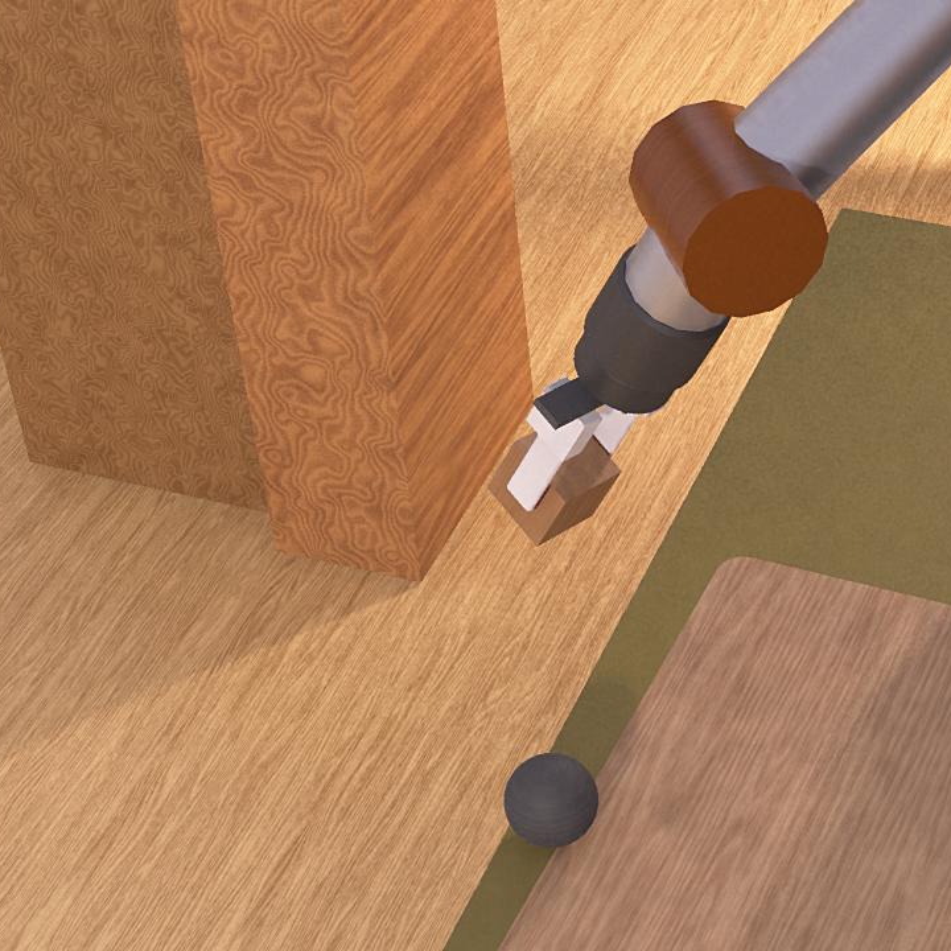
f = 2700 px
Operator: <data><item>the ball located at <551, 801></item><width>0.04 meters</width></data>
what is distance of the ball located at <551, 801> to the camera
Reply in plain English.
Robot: The scene depth at the ball located at <551, 801> is 1.15 meters.
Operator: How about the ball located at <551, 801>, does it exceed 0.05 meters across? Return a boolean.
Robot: false
